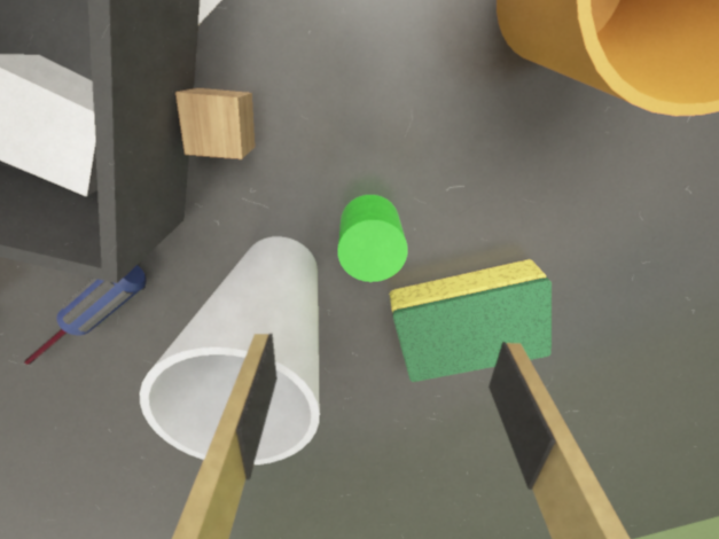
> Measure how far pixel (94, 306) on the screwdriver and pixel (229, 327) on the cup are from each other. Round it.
14 centimeters
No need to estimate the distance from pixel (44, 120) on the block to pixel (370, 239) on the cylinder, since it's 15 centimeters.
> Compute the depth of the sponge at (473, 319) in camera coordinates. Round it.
22 centimeters
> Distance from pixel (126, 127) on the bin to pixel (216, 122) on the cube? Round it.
4 centimeters
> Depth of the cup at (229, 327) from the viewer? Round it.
13 centimeters
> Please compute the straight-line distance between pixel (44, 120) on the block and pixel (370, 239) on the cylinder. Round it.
15 centimeters
